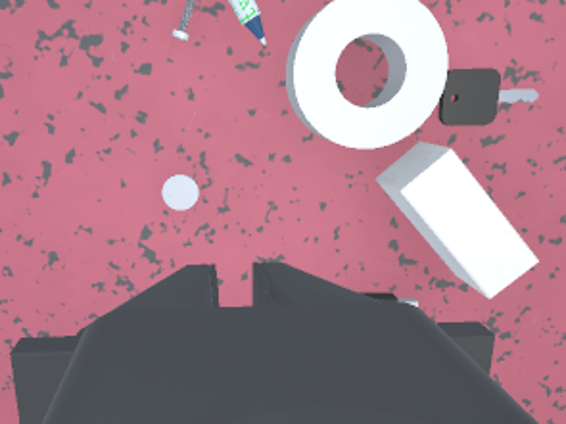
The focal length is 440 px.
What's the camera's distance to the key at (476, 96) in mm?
about 232 millimeters
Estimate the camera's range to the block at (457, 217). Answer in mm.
about 217 millimeters
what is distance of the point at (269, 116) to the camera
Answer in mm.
about 218 millimeters
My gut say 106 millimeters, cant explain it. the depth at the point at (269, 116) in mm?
about 218 millimeters
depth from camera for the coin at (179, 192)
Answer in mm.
about 217 millimeters
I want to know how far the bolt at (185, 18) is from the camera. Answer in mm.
about 193 millimeters
